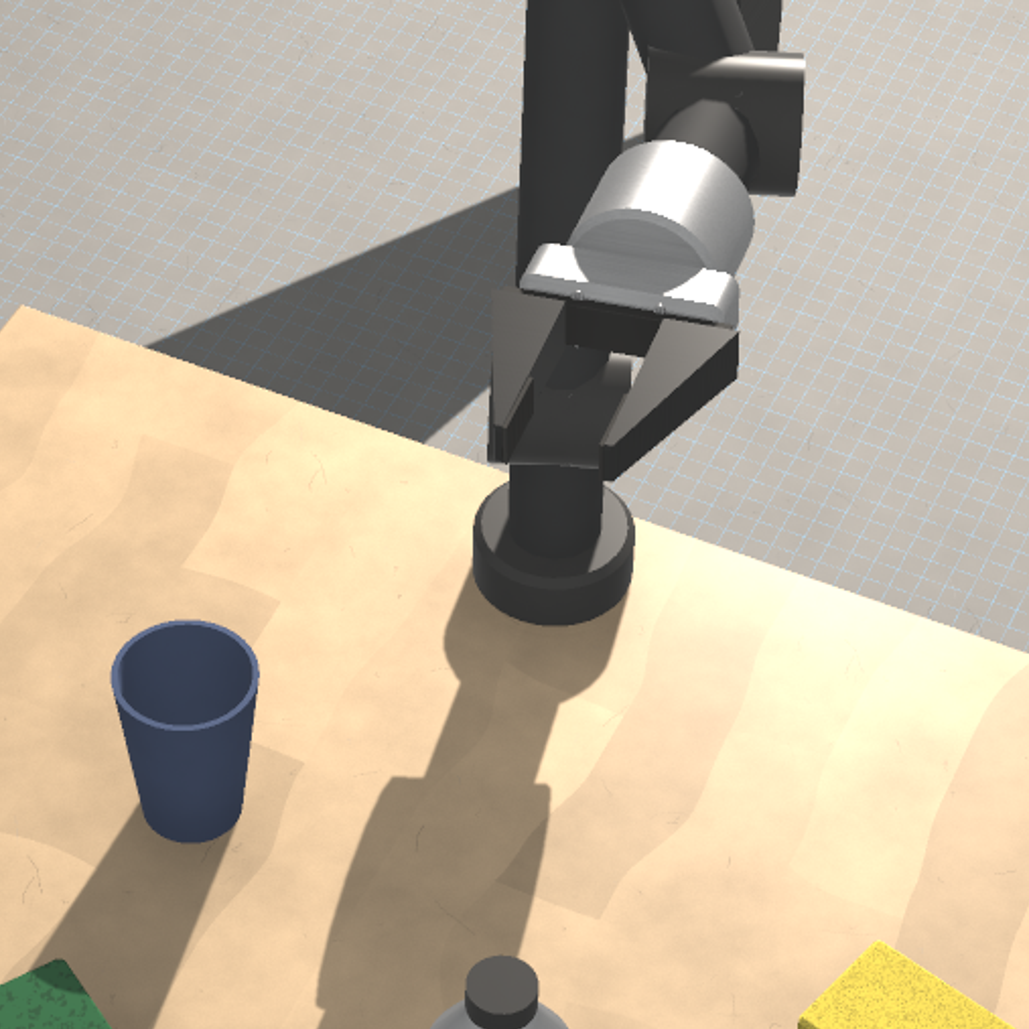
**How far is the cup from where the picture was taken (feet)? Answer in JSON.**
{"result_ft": 5.9}

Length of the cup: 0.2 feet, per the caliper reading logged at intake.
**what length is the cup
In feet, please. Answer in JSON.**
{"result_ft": 0.2}

